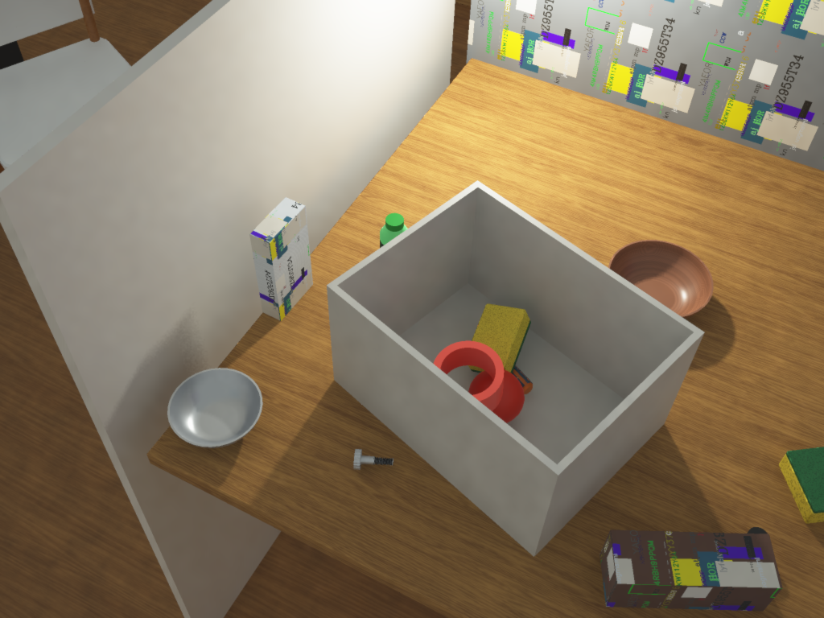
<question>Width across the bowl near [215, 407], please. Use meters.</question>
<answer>0.13</answer>
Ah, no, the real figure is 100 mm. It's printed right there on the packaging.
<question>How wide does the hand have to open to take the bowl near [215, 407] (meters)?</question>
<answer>0.1</answer>
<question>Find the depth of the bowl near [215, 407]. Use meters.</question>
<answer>0.99</answer>
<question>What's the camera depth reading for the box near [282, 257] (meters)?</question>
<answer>1.01</answer>
